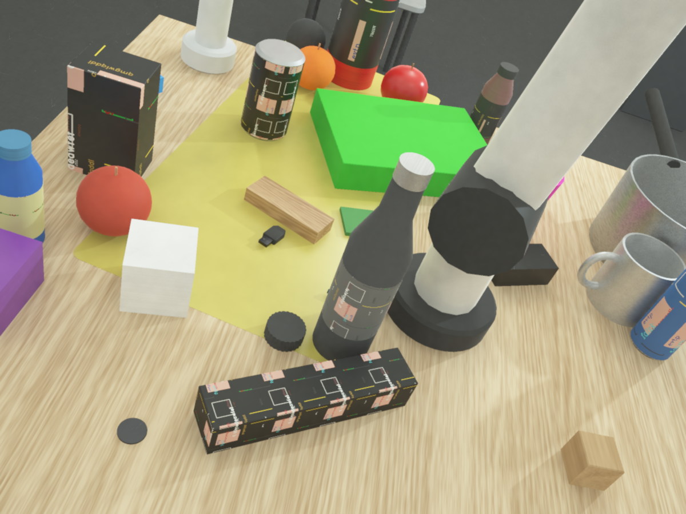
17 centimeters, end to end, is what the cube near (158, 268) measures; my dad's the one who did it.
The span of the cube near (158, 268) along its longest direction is 17 centimeters.
